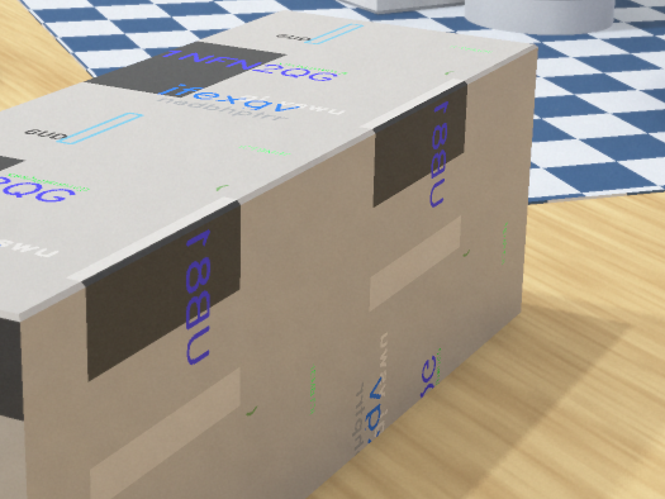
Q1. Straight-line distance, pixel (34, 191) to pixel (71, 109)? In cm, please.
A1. 5.4 centimetres

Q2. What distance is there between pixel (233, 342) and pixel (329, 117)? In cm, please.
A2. 6.5 centimetres

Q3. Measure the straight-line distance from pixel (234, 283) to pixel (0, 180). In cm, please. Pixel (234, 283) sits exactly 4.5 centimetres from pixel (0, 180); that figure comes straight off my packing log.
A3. 4.5 centimetres

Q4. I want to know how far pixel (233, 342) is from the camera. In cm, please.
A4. 31.3 centimetres

